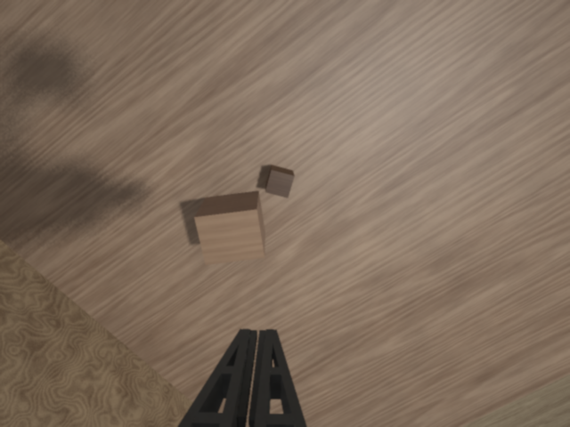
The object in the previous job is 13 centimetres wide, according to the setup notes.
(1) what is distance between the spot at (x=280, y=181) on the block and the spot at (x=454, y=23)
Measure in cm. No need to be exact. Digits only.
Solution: 21
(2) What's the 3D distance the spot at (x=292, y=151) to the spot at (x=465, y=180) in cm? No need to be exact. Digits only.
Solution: 19
